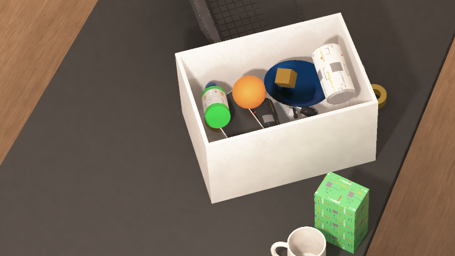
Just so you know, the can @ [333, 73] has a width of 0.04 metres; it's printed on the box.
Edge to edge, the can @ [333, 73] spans 0.04 metres.
